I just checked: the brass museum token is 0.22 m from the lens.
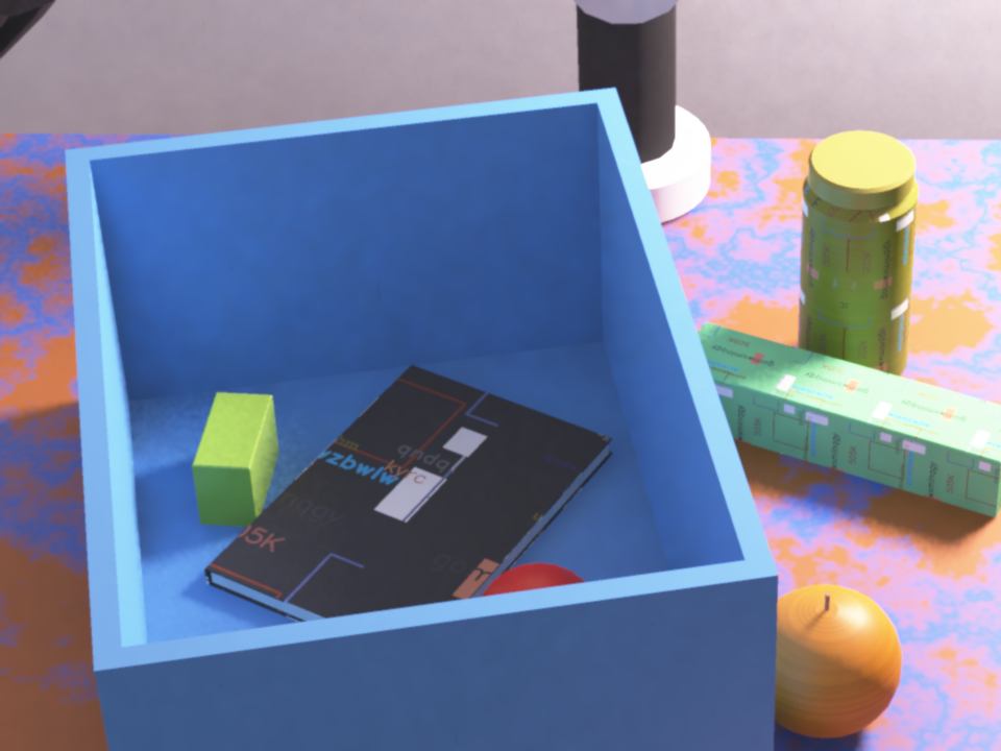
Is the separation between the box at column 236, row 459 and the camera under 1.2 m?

No

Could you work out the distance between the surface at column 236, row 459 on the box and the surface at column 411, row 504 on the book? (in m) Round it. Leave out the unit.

0.1

